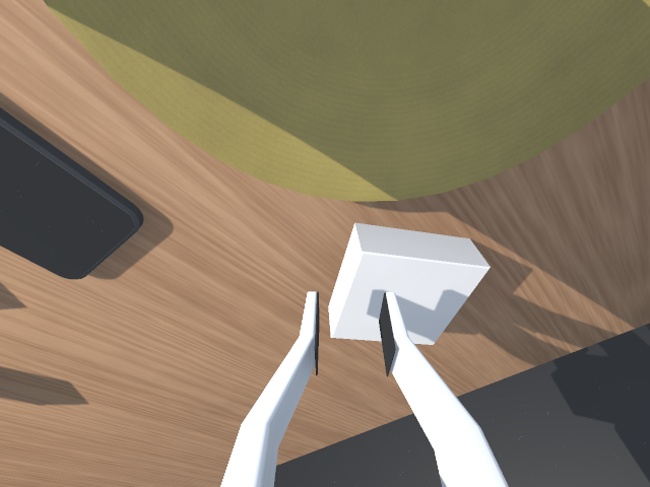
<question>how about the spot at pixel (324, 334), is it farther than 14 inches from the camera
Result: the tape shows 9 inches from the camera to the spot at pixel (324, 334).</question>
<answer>no</answer>
